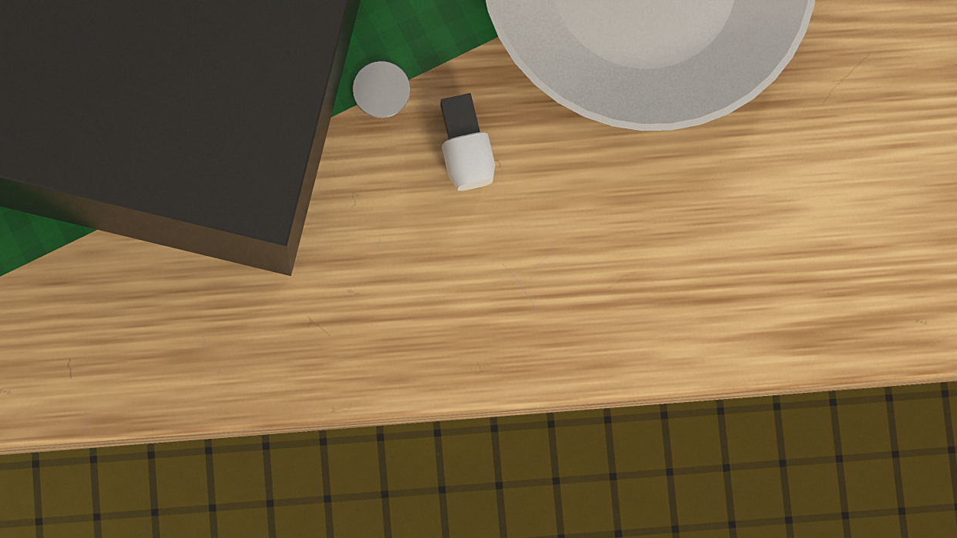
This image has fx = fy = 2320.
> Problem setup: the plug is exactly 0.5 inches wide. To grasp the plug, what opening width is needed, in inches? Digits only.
0.5
